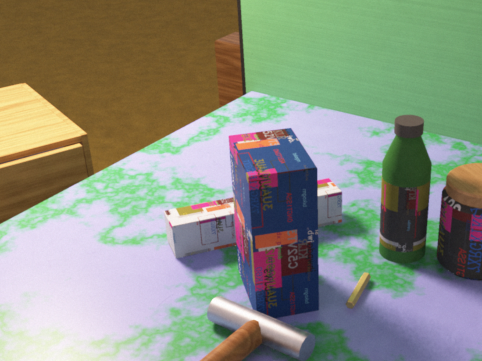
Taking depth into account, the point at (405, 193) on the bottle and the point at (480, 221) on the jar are 8.3 cm apart.
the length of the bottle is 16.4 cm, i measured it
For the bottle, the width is 5 cm.
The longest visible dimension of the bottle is 16.4 cm.
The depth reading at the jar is 80.3 cm.
